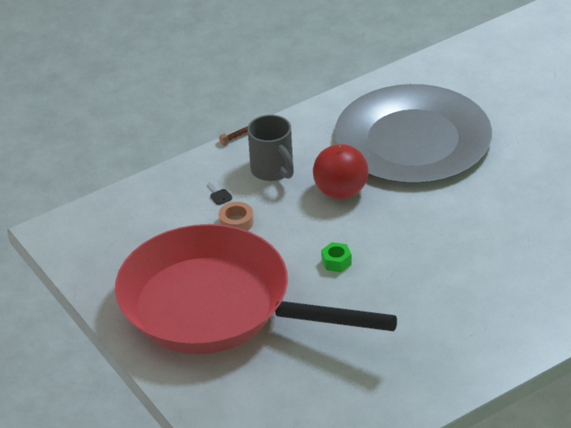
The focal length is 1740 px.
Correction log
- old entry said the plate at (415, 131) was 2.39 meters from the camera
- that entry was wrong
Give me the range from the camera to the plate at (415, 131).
2.71 meters.
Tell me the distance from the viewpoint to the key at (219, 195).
Estimated at 2.61 meters.
